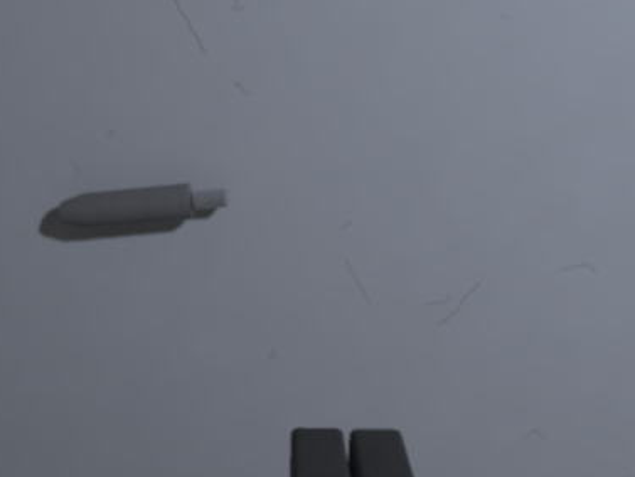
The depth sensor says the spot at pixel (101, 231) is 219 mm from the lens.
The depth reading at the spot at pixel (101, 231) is 219 mm.
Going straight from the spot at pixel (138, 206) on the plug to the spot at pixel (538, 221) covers 122 mm.
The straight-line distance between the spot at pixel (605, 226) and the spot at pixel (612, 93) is 41 mm.
